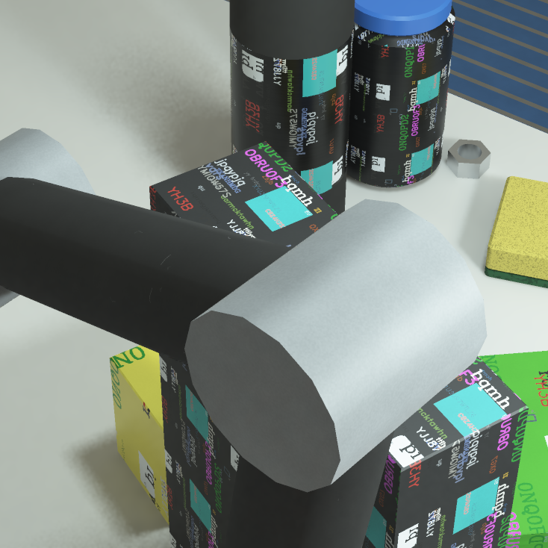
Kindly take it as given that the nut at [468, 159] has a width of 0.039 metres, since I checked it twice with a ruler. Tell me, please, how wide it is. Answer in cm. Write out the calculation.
Physical span ≈ 3.9 cm (from the question)
So the width is 3.9 cm.
